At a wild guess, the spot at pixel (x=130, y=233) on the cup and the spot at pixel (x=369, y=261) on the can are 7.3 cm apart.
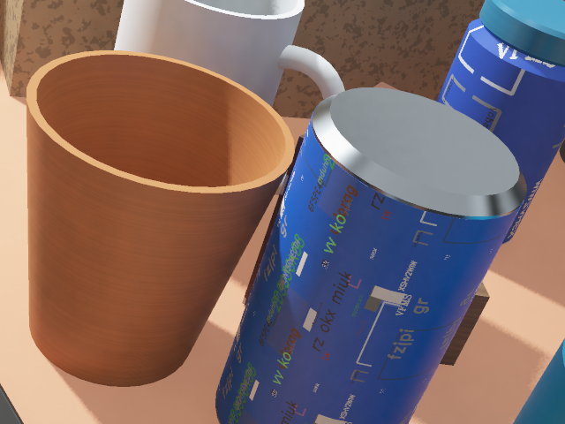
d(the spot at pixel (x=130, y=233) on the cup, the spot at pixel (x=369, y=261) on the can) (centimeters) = 7.2
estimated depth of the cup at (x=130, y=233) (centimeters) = 26.8
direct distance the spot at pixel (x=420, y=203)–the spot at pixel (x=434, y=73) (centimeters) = 32.4
